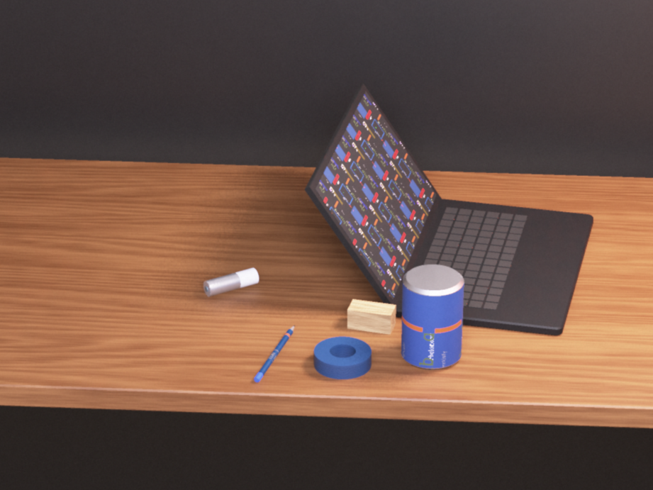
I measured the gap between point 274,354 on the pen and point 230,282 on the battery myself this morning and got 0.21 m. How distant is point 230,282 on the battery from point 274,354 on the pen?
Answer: 0.21 m.
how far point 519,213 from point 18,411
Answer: 1.1 m.
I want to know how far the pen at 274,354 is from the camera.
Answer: 3.51 m.
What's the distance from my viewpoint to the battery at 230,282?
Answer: 3.68 m.
